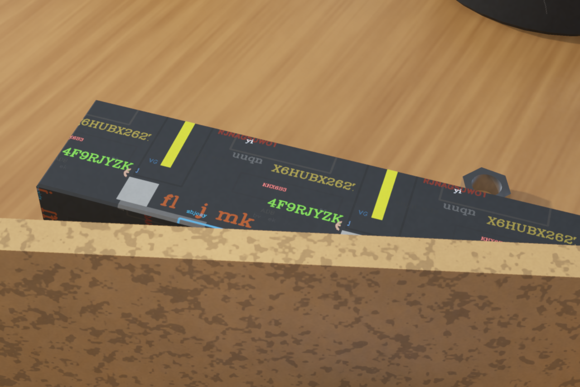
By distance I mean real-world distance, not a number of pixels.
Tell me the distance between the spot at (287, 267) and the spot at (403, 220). 7.2 cm
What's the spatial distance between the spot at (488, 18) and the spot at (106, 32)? 17.1 cm
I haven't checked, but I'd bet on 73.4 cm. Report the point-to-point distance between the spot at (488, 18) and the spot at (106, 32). 17.1 cm
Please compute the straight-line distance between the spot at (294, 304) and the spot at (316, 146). 13.5 cm
